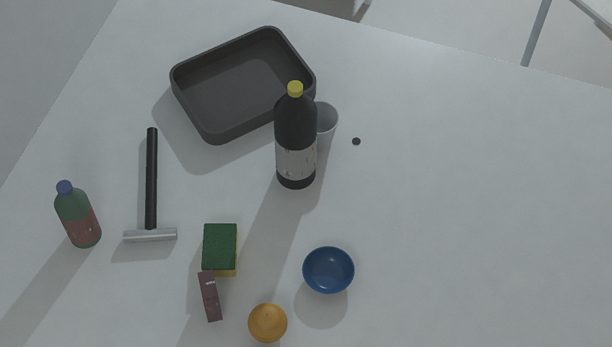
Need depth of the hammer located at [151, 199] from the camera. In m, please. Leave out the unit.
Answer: 1.8
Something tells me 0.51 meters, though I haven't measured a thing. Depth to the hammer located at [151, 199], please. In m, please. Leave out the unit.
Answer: 1.8
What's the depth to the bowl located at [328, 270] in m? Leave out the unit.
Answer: 1.74
